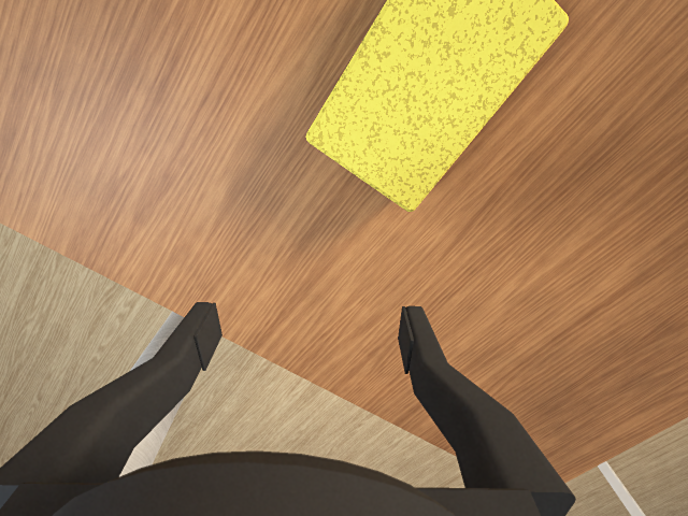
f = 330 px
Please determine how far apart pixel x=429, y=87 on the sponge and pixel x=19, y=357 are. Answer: 75.9 inches
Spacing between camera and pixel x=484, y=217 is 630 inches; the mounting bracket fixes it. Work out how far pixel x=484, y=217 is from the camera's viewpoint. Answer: That 630 inches doesn't fit this picture. I'd estimate 8.7 inches.
